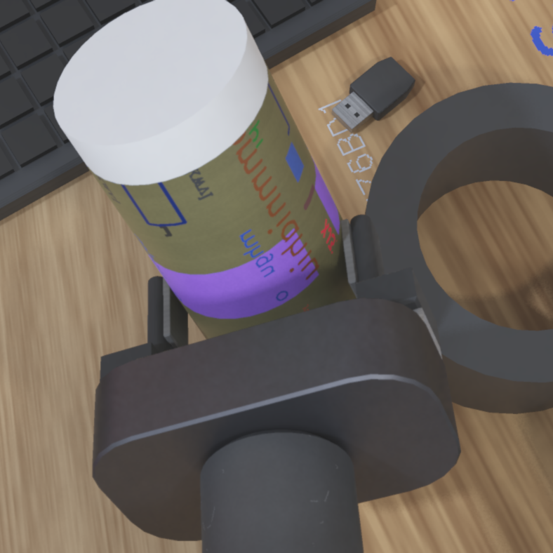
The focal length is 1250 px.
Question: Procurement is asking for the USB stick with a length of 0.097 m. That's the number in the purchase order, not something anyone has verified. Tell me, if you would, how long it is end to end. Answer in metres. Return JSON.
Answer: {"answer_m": 0.034}

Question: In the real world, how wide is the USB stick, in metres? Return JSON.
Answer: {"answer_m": 0.019}

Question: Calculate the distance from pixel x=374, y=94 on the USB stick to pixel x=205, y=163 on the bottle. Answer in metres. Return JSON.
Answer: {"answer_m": 0.197}

